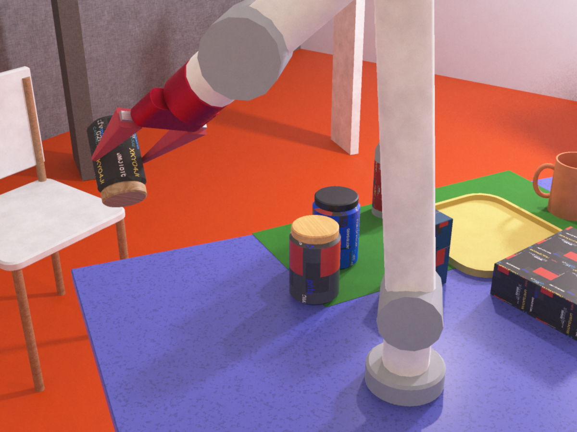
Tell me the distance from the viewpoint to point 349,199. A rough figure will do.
About 128 cm.
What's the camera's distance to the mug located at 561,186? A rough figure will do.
About 147 cm.
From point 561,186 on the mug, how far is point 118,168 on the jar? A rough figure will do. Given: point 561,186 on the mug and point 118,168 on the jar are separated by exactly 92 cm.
92 cm.
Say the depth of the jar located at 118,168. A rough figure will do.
About 94 cm.
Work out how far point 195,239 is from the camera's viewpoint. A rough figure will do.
About 315 cm.
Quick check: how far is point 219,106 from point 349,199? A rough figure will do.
About 50 cm.
